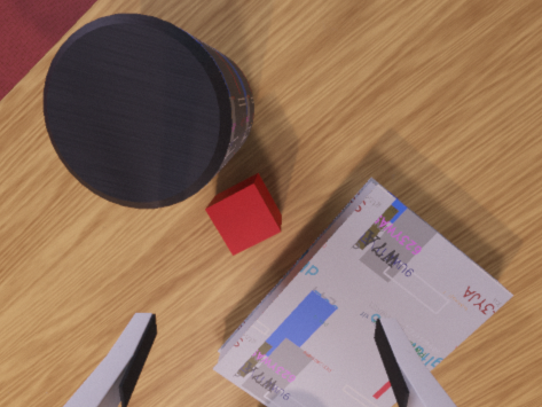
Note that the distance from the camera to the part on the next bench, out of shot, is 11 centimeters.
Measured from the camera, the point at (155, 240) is 28 centimeters away.
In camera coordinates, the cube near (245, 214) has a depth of 24 centimeters.
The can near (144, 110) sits 15 centimeters from the camera.
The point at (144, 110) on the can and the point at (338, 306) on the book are 18 centimeters apart.
